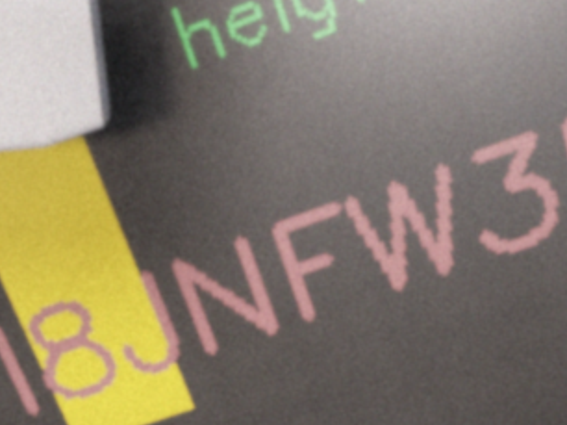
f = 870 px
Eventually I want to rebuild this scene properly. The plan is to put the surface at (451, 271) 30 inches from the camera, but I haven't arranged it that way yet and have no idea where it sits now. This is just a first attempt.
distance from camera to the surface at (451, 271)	4.1 inches
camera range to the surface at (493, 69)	3.9 inches
